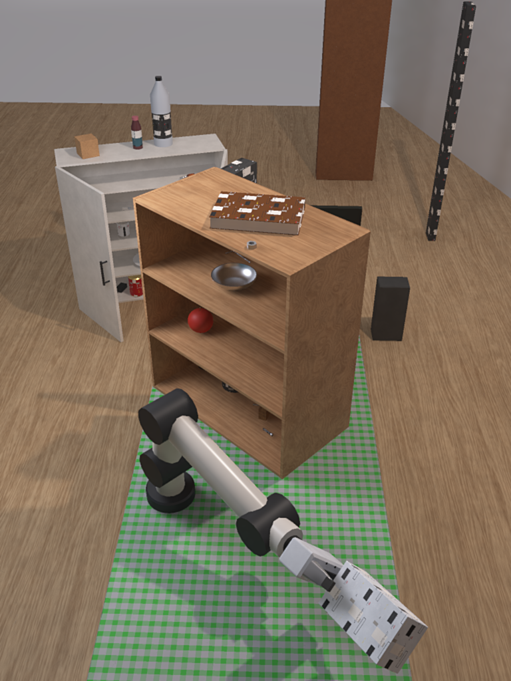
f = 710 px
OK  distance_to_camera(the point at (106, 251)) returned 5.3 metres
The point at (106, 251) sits 5.3 metres from the camera.
